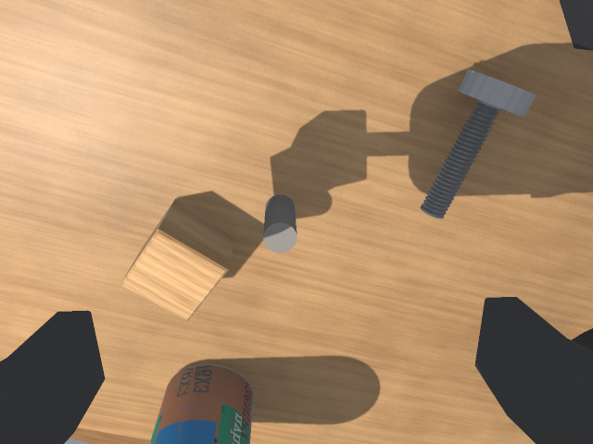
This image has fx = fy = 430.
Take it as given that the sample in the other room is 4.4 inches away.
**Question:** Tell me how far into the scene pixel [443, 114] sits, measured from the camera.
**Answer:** Approximately 7.7 inches.

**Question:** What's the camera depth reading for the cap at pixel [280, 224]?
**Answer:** Roughly 7.2 inches from the viewpoint.

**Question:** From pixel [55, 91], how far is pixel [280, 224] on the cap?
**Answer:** Somewhere around 4.5 inches.

